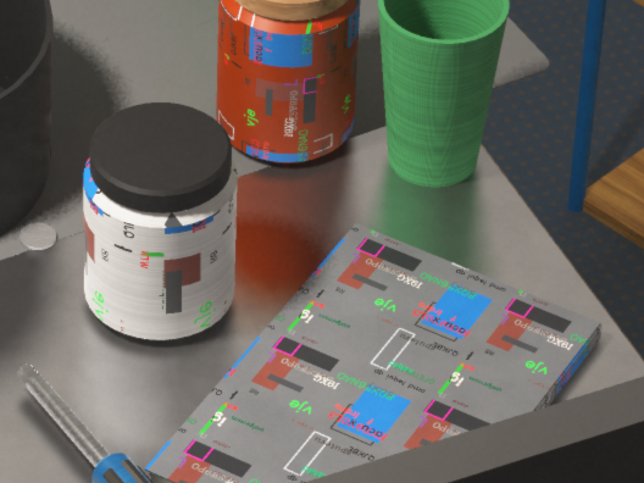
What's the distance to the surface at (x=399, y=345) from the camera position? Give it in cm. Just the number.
196

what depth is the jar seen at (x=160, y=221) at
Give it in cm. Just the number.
191

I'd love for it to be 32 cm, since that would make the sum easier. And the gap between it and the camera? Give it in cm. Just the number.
191

